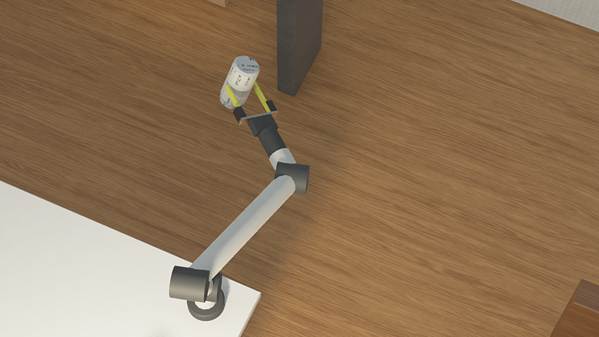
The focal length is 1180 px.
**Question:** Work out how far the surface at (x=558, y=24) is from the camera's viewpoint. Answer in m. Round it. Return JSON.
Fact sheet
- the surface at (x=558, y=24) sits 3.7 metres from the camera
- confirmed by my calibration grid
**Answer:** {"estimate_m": 3.7}

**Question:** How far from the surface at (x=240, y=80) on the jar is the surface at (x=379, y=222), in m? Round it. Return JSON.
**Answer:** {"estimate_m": 0.9}

